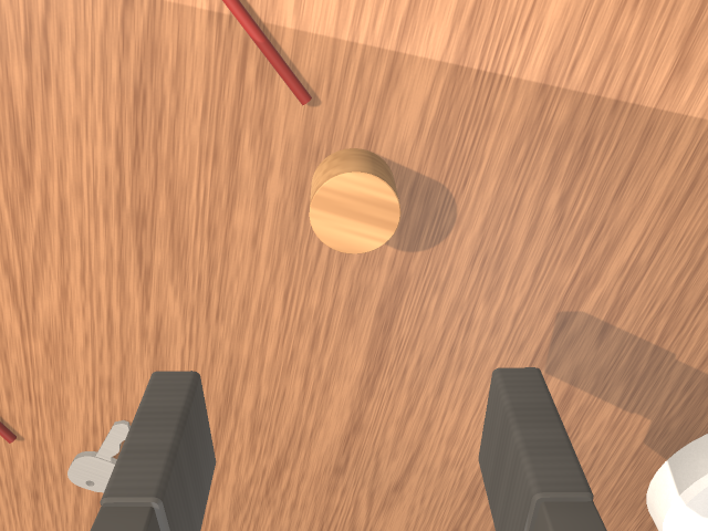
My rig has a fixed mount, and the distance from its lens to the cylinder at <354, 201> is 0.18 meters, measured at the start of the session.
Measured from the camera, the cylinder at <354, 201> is 0.18 meters away.
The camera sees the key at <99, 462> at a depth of 0.263 meters.
